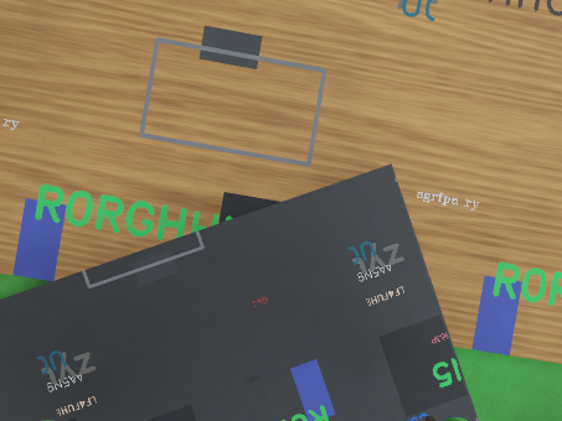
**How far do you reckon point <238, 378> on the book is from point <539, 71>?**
14.7 cm

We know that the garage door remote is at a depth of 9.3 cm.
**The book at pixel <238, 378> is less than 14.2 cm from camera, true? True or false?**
False

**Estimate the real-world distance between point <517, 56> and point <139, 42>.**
13 cm

